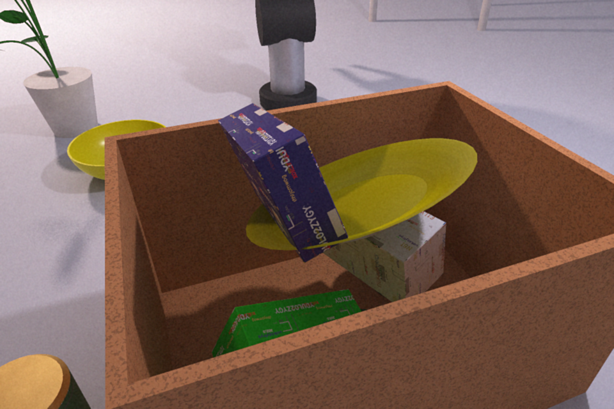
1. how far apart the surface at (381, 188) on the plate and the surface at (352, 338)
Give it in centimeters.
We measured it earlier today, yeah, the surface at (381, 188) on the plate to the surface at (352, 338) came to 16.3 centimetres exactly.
Between the surface at (381, 188) on the plate and the surface at (352, 338), the distance is 16.3 centimeters.
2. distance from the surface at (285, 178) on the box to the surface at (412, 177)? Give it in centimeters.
Straight-line distance, the surface at (285, 178) on the box to the surface at (412, 177): 13.5 centimeters.
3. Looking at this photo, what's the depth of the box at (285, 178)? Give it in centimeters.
The box at (285, 178) is at a depth of 24.4 centimeters.
